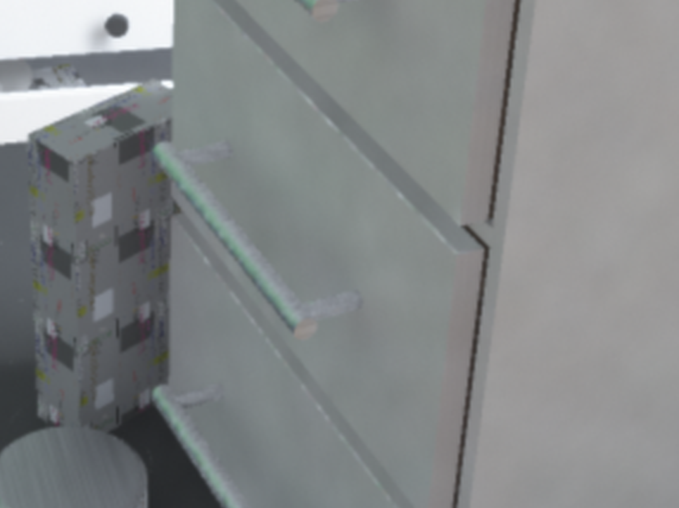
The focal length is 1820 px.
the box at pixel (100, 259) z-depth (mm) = 969
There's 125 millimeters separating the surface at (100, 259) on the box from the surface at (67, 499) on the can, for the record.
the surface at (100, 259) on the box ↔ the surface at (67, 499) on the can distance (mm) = 125
